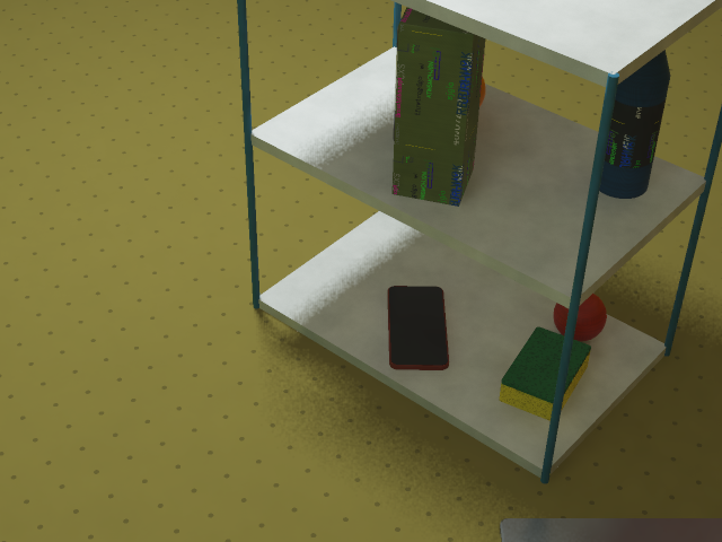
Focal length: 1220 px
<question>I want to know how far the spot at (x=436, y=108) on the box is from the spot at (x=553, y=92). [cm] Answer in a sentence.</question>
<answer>The straight-line distance between the spot at (x=436, y=108) on the box and the spot at (x=553, y=92) is 80.3 centimeters.</answer>
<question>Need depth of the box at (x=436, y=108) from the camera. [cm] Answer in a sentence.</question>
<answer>The z-distance from the camera to the box at (x=436, y=108) is 123.2 centimeters.</answer>
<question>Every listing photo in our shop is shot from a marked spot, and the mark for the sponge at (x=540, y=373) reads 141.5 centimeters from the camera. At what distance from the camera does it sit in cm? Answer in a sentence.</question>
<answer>The camera sees the sponge at (x=540, y=373) at a depth of 141.5 centimeters.</answer>
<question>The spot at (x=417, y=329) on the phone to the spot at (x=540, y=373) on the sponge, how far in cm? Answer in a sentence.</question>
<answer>Taking depth into account, the spot at (x=417, y=329) on the phone and the spot at (x=540, y=373) on the sponge are 17.3 centimeters apart.</answer>
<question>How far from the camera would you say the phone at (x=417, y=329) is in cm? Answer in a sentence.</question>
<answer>The depth at the phone at (x=417, y=329) is 150.9 centimeters.</answer>
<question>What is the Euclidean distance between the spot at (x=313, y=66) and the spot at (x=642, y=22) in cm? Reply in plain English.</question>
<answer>Straight-line distance, the spot at (x=313, y=66) to the spot at (x=642, y=22): 100.5 centimeters.</answer>
